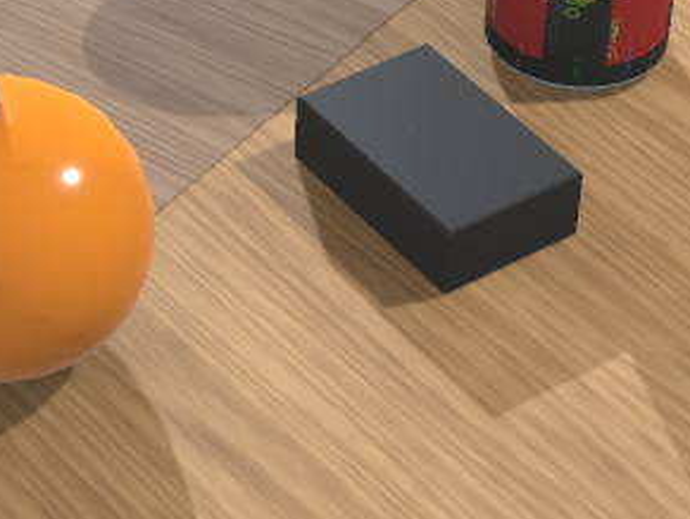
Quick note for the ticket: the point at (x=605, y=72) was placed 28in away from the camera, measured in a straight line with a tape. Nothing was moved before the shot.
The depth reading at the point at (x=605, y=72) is 28in.
